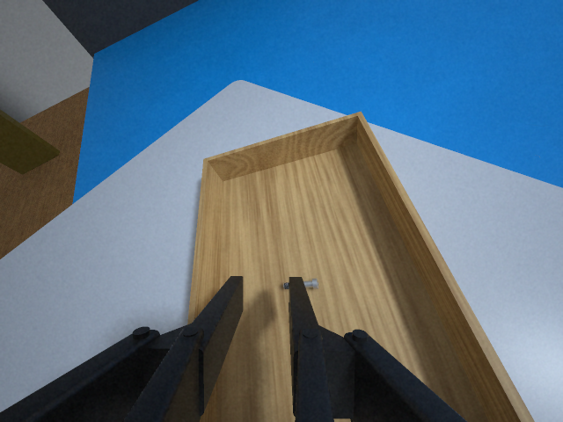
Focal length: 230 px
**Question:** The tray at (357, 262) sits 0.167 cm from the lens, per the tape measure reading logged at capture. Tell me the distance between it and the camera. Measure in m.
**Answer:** Roughly 0.167 m. The 0.167 cm figure must have the wrong number or unit.

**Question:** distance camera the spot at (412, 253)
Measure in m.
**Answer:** 0.156 m

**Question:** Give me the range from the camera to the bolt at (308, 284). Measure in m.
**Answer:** 0.162 m

